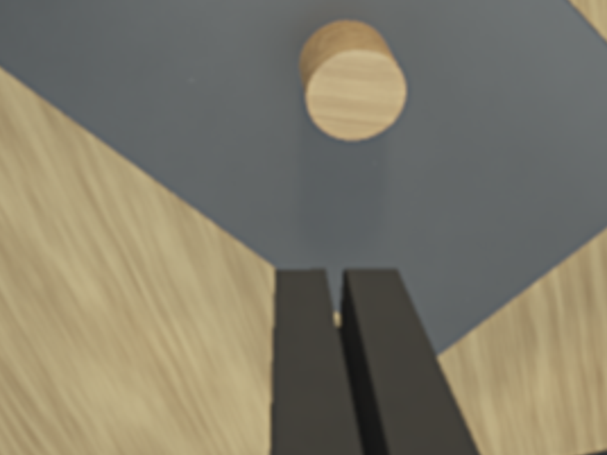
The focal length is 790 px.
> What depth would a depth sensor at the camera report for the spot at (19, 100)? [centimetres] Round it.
around 25 cm
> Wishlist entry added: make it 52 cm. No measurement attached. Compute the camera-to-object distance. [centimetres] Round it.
around 25 cm
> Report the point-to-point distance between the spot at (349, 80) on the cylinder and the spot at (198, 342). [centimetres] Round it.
around 15 cm
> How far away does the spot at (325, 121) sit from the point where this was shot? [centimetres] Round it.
around 20 cm
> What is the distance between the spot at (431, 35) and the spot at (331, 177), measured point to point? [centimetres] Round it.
around 5 cm
